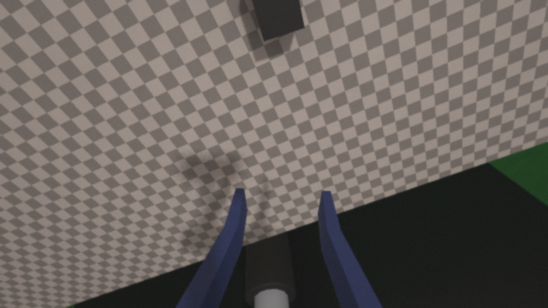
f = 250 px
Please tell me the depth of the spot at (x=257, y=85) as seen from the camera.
approx. 10.1 in
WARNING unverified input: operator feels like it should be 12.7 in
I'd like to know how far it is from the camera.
approx. 10.1 in
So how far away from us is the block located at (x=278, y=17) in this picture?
approx. 7.5 in
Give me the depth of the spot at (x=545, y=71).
approx. 10.7 in
